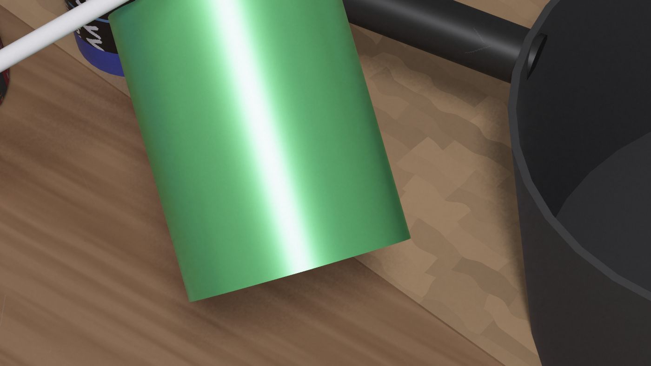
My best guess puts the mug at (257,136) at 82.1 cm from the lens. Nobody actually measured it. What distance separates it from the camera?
66.7 cm
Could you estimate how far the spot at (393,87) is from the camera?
96.9 cm
